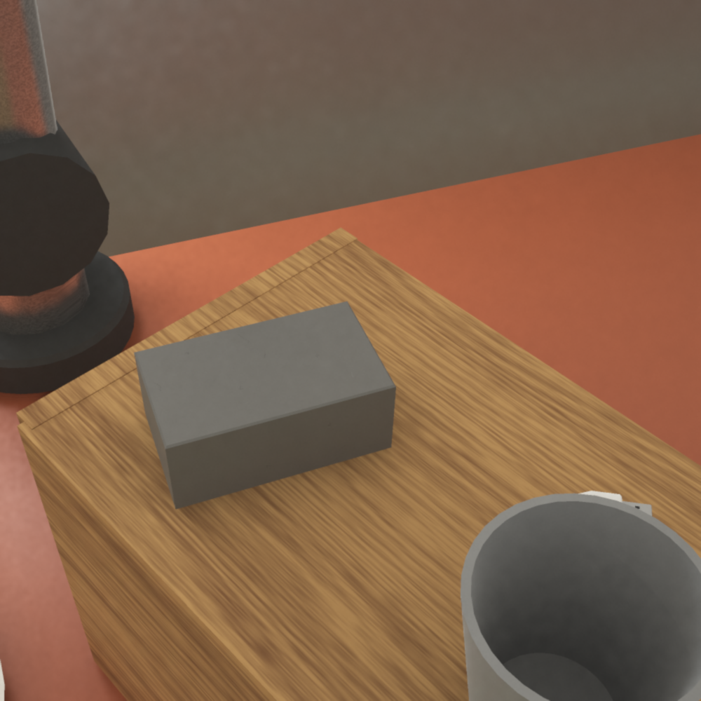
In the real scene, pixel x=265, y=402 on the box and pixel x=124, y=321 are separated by 0.384 m, point to point.
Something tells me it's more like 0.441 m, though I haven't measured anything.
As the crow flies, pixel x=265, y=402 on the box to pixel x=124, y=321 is 0.384 m.
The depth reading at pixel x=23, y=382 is 0.707 m.
